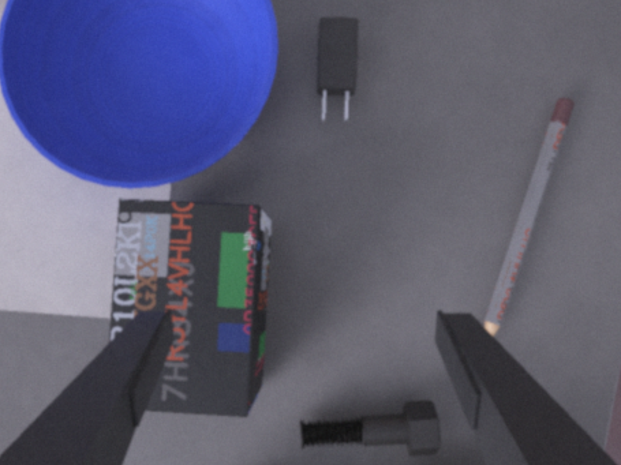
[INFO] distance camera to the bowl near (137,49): 34.4 cm
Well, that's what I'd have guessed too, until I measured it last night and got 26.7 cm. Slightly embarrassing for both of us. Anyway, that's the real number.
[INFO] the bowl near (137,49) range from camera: 26.7 cm
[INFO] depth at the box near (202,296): 20.3 cm
